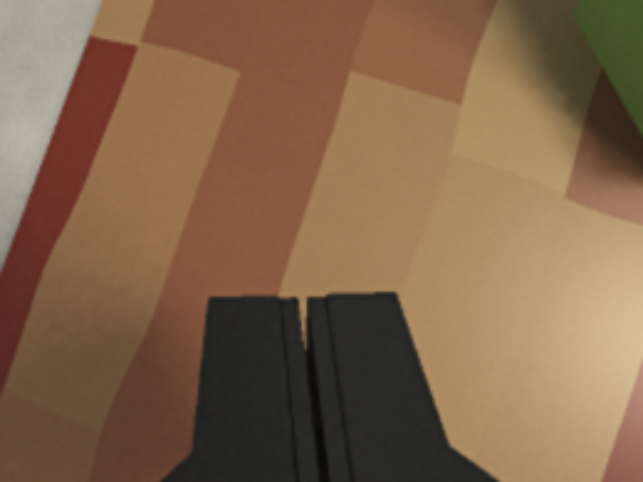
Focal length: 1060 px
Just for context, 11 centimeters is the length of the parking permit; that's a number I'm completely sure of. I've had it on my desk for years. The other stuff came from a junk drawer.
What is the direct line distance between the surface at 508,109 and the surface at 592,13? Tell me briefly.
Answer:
I get 3.3 centimeters.
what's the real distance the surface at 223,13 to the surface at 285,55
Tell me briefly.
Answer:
Around 2.2 centimeters.
